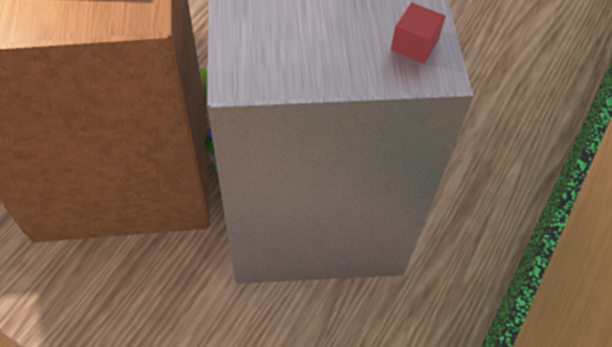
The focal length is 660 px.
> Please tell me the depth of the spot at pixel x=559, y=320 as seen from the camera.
208.5cm
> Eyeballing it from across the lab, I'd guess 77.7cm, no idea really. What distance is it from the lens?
208.5cm
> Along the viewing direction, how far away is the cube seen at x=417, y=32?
71.4cm
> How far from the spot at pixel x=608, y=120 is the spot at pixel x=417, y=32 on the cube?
55.7cm
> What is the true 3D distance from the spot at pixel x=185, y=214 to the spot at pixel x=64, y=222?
20.4cm
